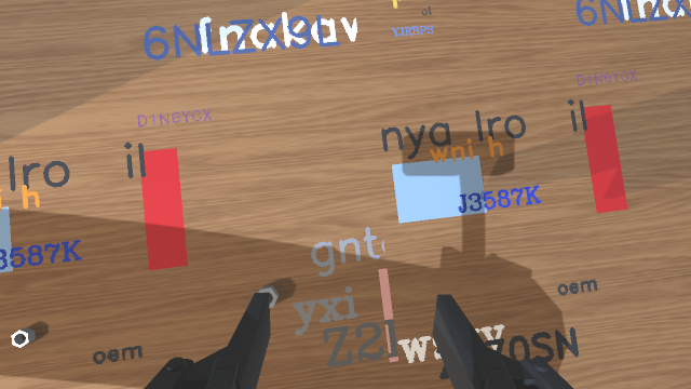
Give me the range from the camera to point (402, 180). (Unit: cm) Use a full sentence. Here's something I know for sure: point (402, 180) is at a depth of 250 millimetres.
The camera is separated from point (402, 180) by 25 cm.
